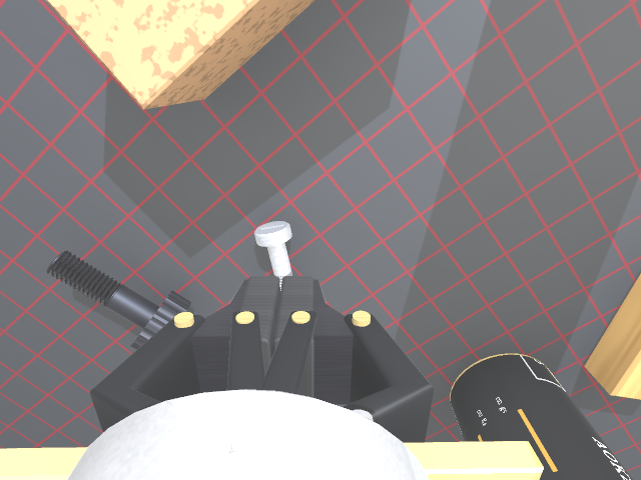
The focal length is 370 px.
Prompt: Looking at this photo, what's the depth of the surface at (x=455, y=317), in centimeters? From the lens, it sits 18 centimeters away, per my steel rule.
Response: 18 centimeters

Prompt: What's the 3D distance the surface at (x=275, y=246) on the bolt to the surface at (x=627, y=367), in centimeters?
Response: 16.7 centimeters

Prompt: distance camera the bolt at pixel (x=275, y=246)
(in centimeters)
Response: 15.3 centimeters

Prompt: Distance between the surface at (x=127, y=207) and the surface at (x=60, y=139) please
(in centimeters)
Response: 3.6 centimeters

